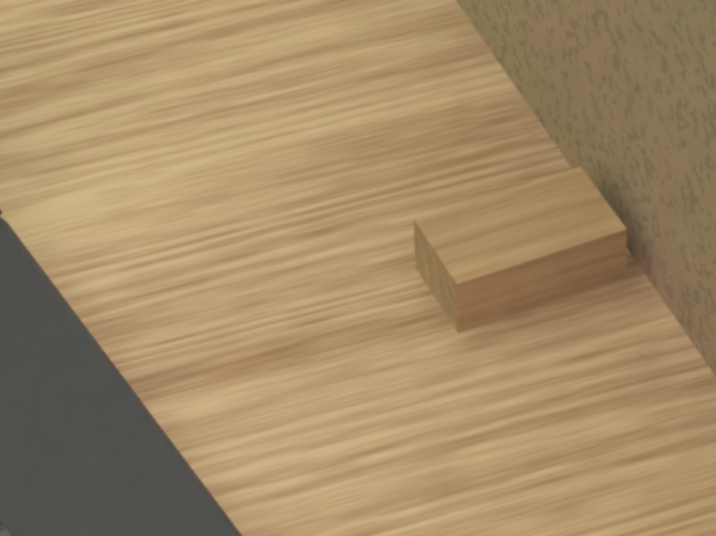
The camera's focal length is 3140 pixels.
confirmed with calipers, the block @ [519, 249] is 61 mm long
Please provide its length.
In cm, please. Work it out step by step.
Physical size = 6.1 cm (your figure)
No estimate is needed, so the answer is 6.1 cm.
